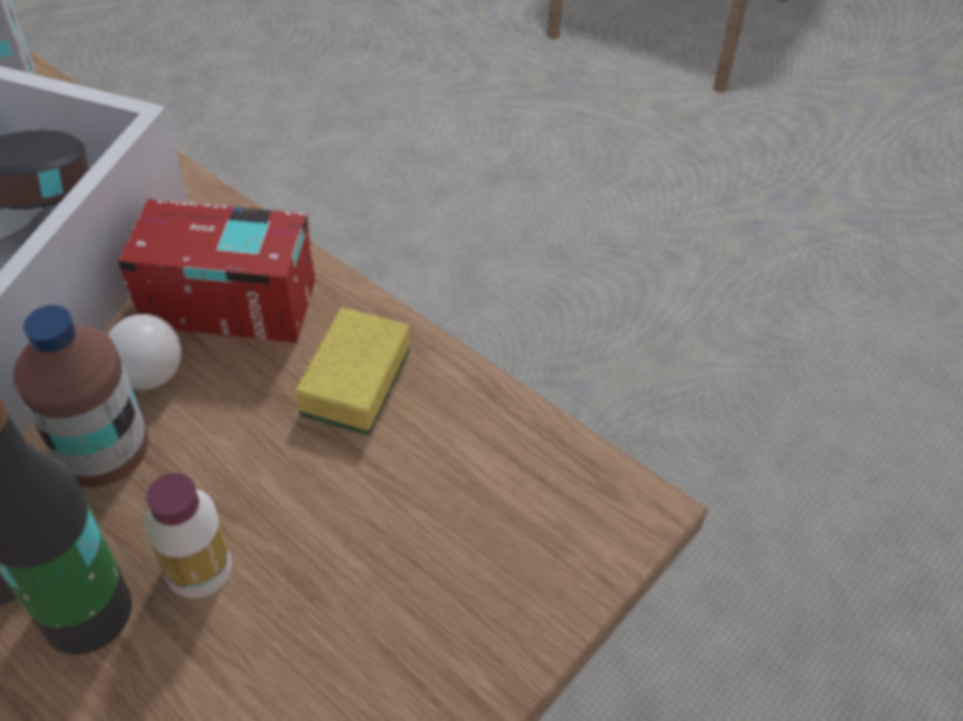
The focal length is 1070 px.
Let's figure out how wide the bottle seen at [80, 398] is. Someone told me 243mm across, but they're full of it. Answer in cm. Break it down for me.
Depth ≈ 70.4 cm
Edge pixels: (32, 417), (124, 371)
Apparent size = sqrt((124 - 32)^2 + (417 - 371)^2) = 103 px
True size = depth * apparent size / focal length = 70.4 * 103 / 1070 = 6.8 cm
